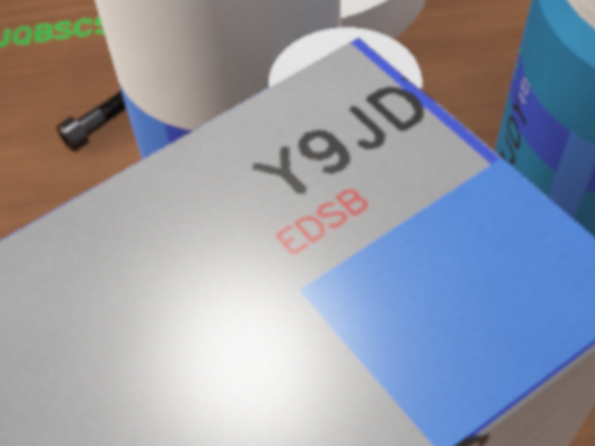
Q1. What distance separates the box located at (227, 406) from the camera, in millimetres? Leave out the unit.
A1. 95

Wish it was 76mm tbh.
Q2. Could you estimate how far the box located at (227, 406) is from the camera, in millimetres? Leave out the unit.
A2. 95

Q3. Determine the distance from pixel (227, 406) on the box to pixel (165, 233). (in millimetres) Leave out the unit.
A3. 25

